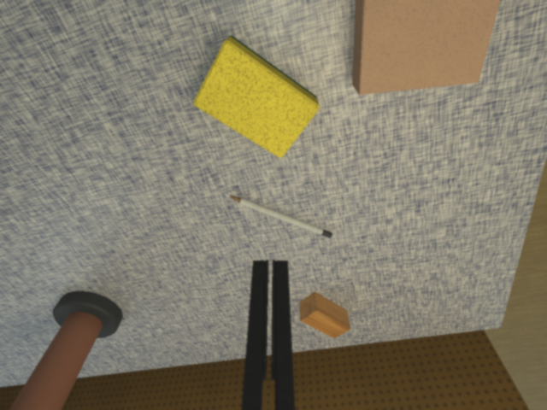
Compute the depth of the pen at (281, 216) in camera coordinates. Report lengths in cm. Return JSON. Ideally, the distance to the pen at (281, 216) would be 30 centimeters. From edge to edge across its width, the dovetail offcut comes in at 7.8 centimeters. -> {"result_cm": 33.9}
